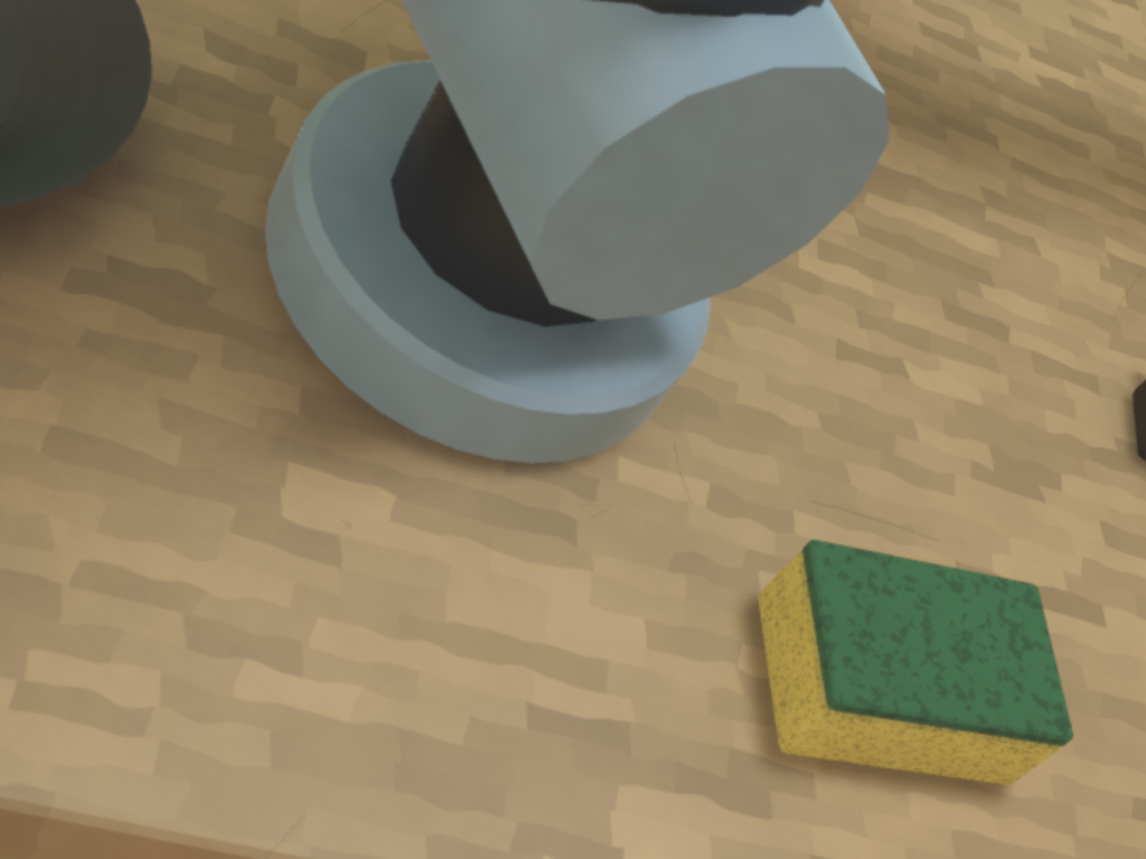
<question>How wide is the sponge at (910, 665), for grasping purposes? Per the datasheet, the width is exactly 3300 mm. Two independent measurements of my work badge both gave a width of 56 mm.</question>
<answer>I think there's been a mix-up: it looks like 65 mm, not 3300 mm.</answer>
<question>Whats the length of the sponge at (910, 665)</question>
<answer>96 mm.</answer>
